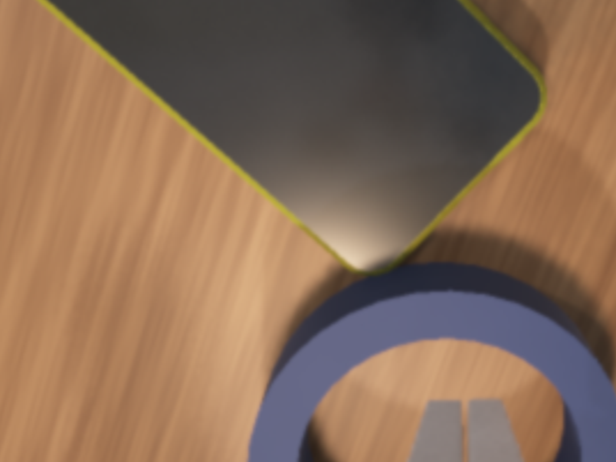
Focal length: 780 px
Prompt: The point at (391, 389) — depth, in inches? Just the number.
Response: 9

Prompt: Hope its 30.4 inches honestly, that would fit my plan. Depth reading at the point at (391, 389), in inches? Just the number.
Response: 9

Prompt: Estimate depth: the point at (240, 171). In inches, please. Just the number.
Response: 8.1

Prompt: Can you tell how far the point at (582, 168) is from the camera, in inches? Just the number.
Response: 8

